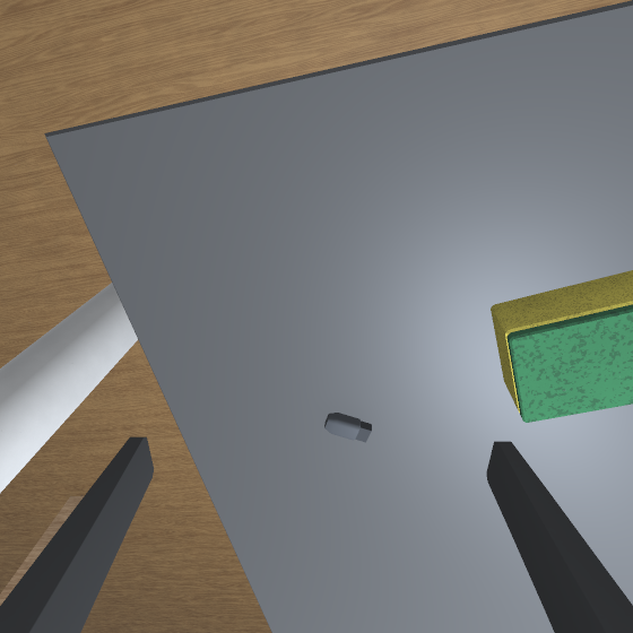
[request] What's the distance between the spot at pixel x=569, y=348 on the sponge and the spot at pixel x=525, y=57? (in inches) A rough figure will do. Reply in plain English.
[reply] The spot at pixel x=569, y=348 on the sponge and the spot at pixel x=525, y=57 are 6 inches apart.
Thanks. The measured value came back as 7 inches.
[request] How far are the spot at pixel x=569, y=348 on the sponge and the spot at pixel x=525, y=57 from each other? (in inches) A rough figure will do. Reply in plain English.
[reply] The 3D distance between the spot at pixel x=569, y=348 on the sponge and the spot at pixel x=525, y=57 comes to 7 inches.
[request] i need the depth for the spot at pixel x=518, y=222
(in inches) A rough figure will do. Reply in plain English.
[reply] The spot at pixel x=518, y=222 has a depth from the camera of 11 inches.
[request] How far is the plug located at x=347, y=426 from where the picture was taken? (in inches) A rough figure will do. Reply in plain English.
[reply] In camera coordinates, the plug located at x=347, y=426 has a depth of 14 inches.
